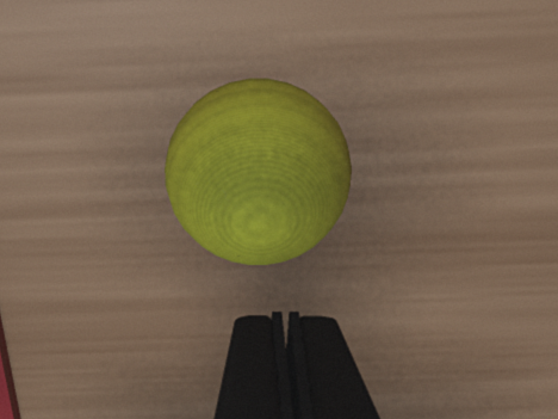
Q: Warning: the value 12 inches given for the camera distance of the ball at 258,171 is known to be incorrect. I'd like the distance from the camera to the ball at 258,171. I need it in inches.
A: Approx. 6.4 inches
